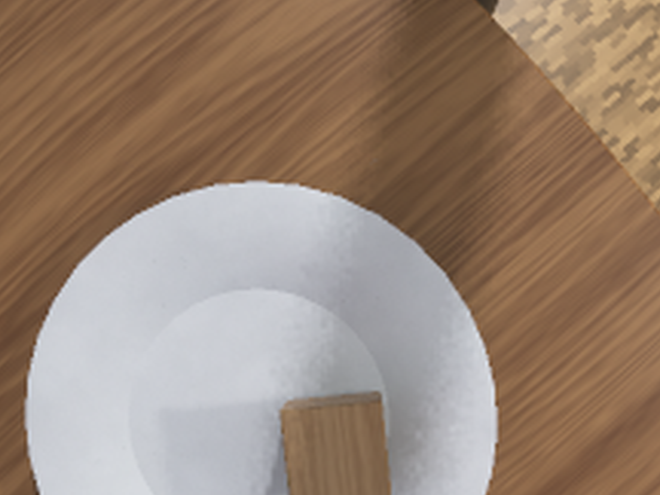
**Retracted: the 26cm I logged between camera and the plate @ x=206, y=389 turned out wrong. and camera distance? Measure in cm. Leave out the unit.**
29.4

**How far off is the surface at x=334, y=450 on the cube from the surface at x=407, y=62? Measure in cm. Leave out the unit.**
15.2

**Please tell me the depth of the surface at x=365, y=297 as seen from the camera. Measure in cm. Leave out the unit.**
28.9

